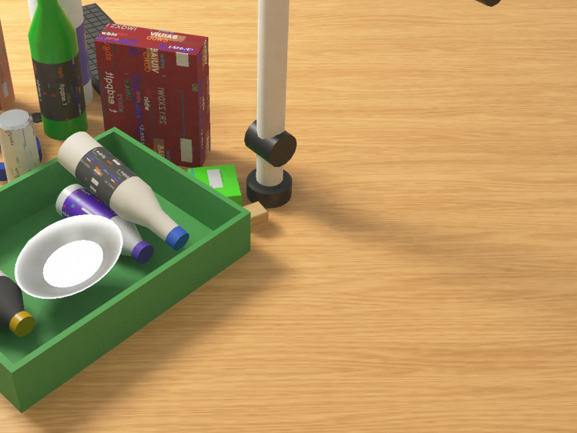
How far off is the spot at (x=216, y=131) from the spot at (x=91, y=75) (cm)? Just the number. 28
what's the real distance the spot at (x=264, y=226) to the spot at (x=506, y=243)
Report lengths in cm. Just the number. 36
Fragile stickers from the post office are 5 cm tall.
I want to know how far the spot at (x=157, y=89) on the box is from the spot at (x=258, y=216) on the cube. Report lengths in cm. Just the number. 26
